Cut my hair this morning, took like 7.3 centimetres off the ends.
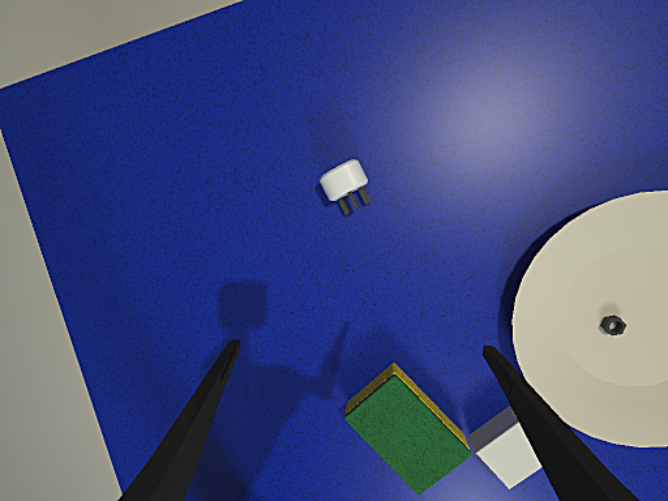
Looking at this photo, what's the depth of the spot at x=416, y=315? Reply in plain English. That's 37.7 centimetres.
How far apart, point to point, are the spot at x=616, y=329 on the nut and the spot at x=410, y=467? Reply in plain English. I get 23.9 centimetres.
